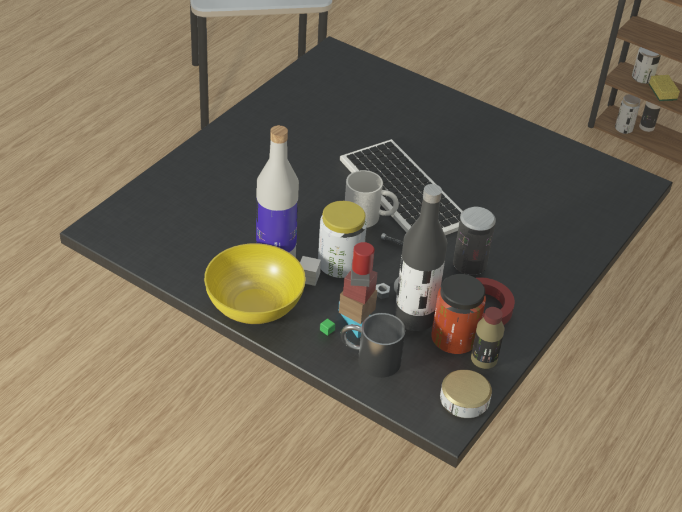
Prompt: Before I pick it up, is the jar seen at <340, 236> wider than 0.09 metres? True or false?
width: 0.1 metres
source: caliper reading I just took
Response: True.

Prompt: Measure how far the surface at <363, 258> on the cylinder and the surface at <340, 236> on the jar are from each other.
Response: 0.17 metres.

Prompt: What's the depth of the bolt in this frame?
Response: 2.74 metres.

